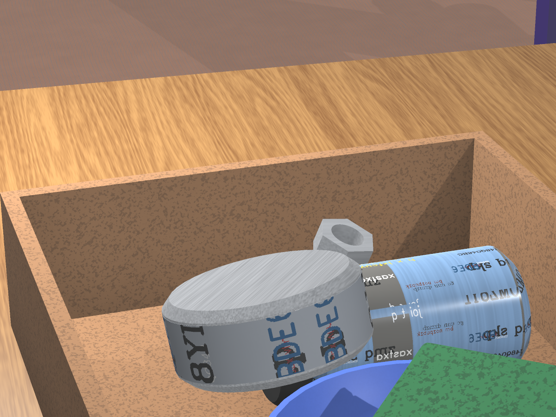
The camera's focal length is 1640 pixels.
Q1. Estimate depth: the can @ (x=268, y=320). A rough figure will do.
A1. 25 in.

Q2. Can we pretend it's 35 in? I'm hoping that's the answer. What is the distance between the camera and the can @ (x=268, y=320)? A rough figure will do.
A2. About 25 in from the camera.

